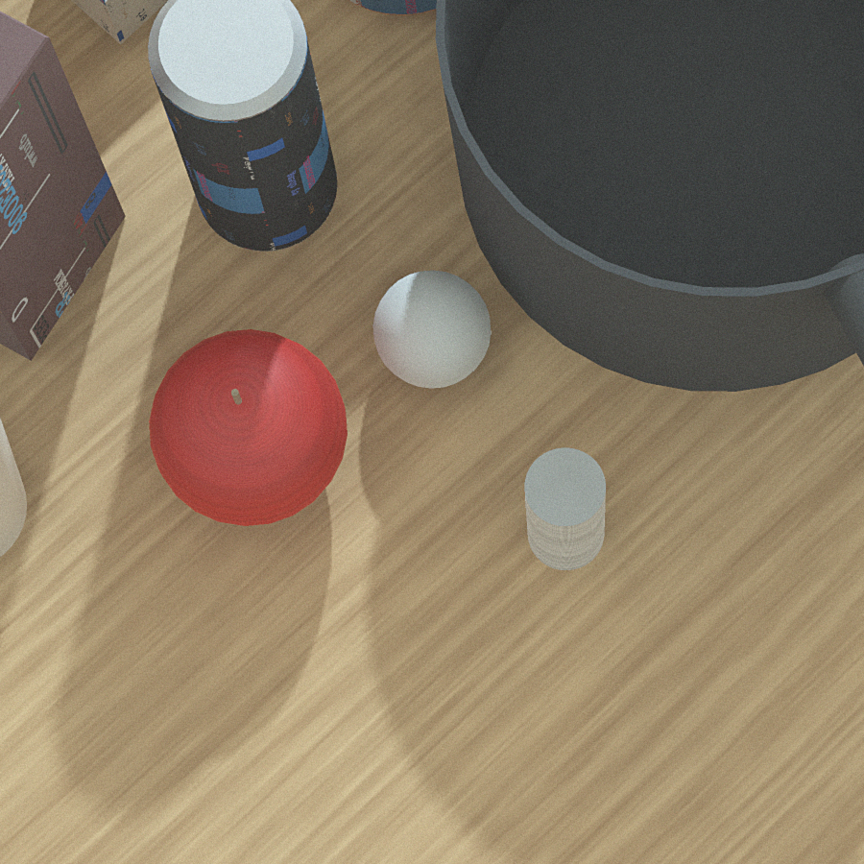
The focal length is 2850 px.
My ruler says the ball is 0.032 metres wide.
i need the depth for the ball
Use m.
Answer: ~0.777 m
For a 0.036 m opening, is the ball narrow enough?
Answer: yes
